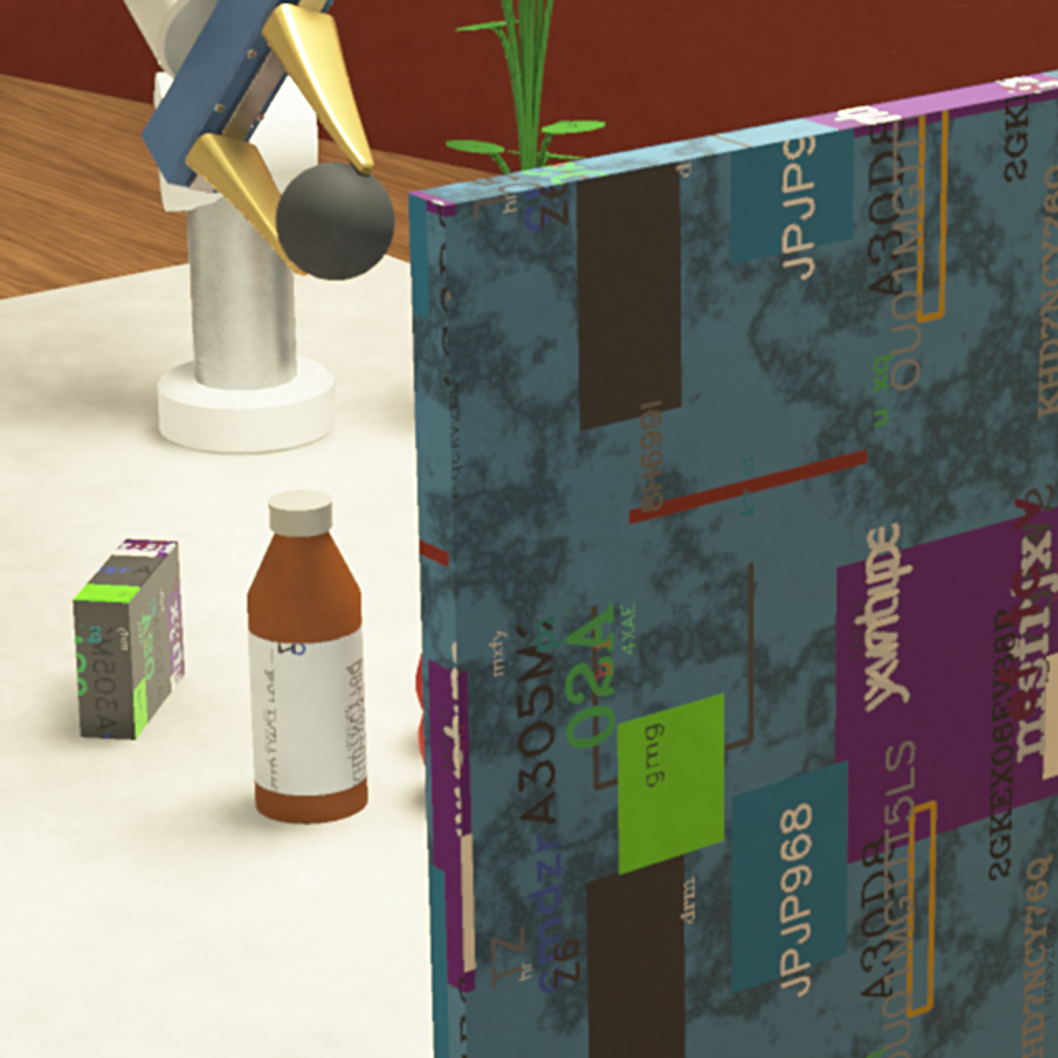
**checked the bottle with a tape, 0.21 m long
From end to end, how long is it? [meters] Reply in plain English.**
The span of the bottle along its longest direction is 0.21 m.

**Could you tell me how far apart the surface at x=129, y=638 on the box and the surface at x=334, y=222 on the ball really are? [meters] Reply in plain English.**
Going straight from the surface at x=129, y=638 on the box to the surface at x=334, y=222 on the ball covers 0.32 m.

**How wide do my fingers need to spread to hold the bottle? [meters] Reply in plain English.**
In reality, the bottle is 0.07 m wide.

